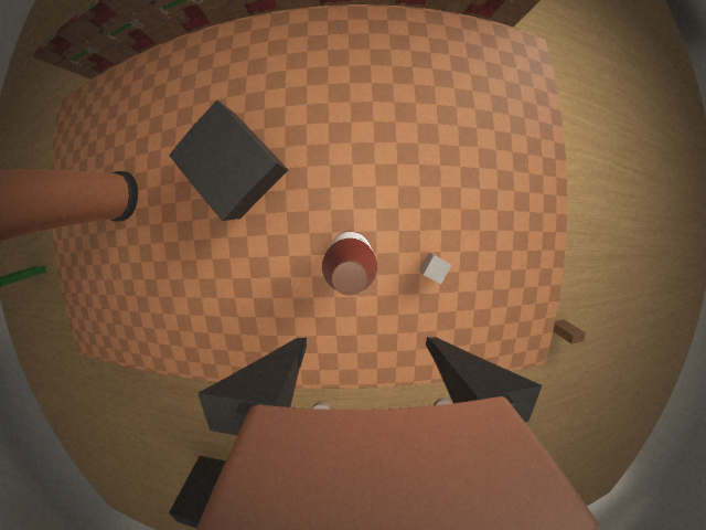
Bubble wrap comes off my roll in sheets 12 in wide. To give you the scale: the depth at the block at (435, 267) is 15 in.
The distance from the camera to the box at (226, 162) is 12.3 in.
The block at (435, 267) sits 15 in from the camera.
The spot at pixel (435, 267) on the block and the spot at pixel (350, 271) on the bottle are 7.2 in apart.
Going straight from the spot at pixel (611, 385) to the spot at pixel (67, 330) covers 192 in.
